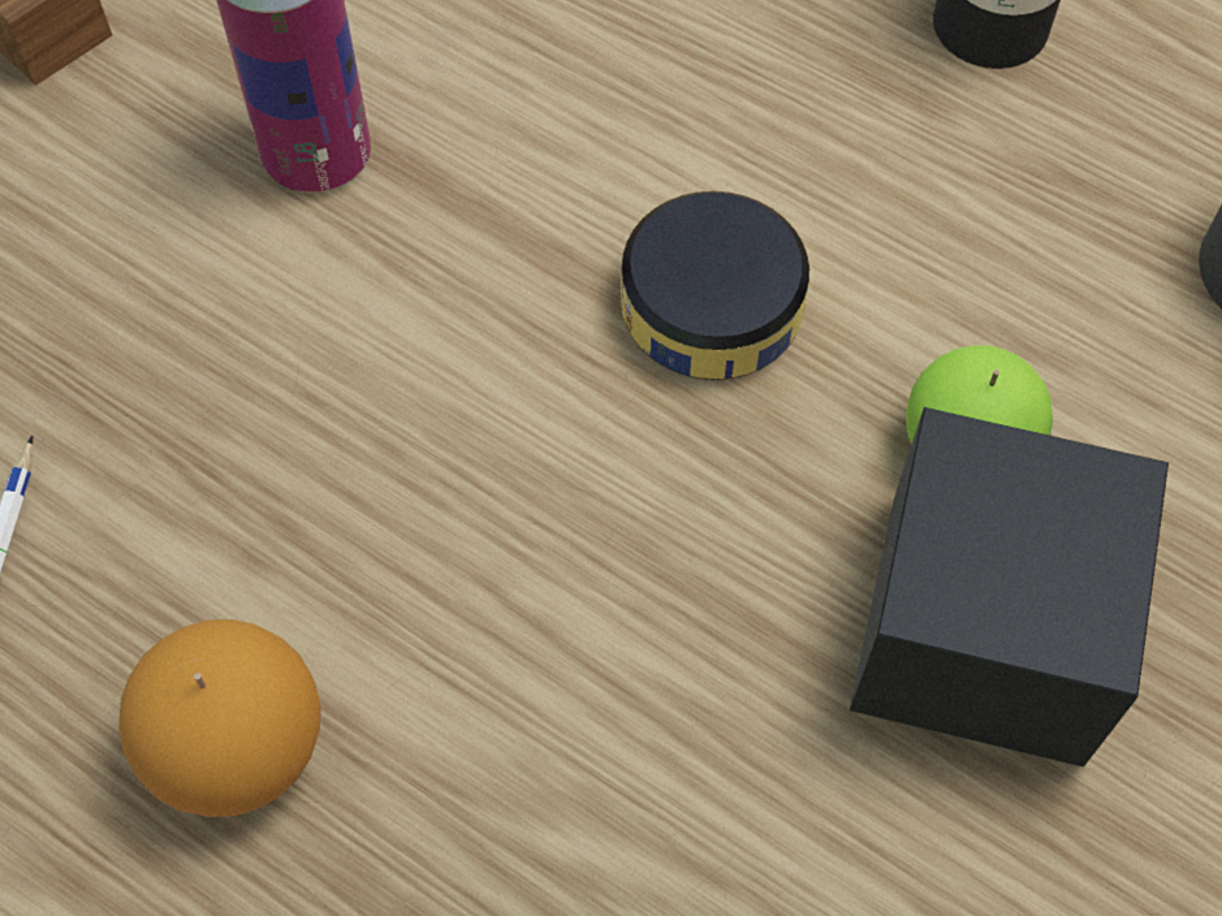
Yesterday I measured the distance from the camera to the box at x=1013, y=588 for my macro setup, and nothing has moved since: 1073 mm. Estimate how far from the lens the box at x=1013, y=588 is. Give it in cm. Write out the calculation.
Depth ≈ 107.3 cm (your figure)
No estimate is needed, so the answer is 107.3 cm.
